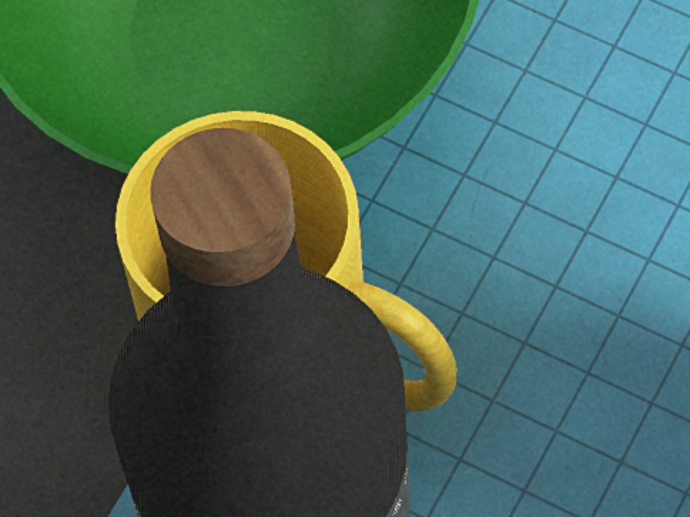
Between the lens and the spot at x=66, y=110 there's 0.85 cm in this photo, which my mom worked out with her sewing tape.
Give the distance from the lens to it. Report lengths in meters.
It looks closer to 0.85 meters, so I'd double-check that 0.85 cm.
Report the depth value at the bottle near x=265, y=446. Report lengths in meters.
about 0.591 meters
